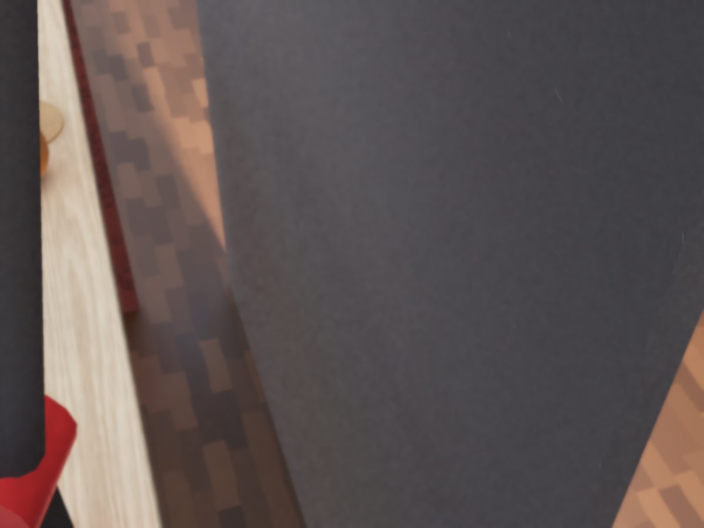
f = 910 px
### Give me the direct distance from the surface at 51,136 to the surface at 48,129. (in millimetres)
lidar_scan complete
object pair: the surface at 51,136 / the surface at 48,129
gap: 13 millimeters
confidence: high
13 millimeters.

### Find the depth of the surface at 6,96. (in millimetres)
269 millimeters.

